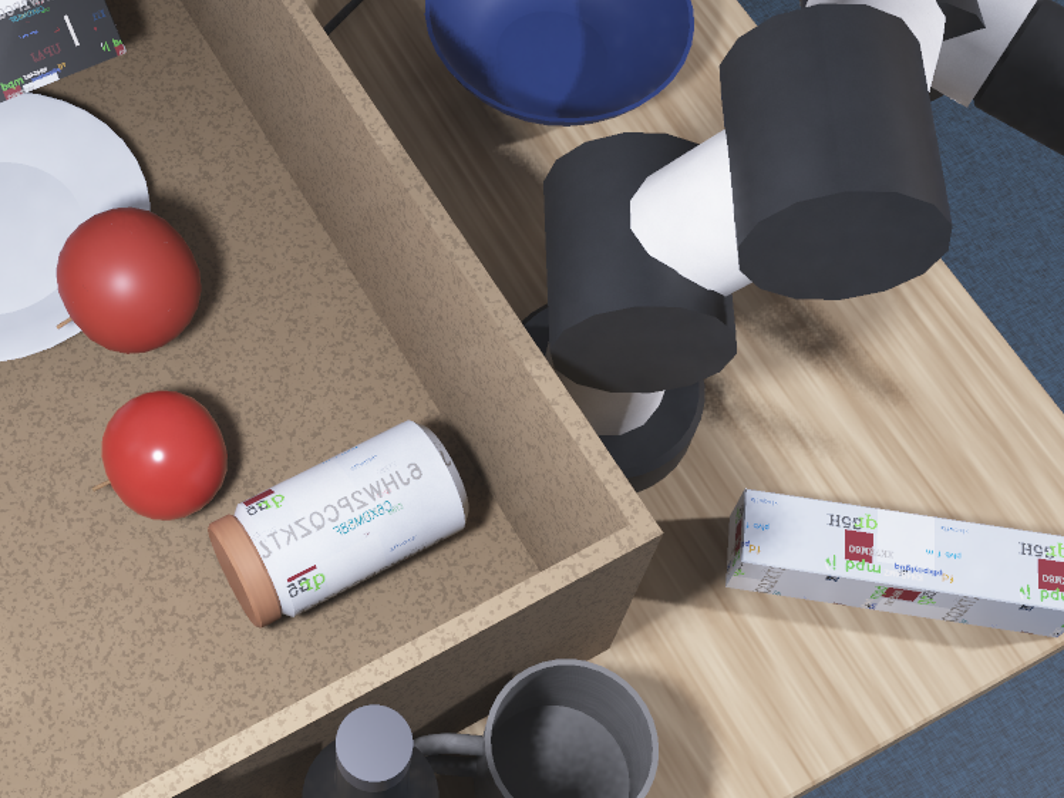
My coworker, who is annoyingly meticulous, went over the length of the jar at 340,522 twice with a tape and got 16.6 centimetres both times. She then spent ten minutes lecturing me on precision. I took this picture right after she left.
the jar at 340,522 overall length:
16.6 centimetres
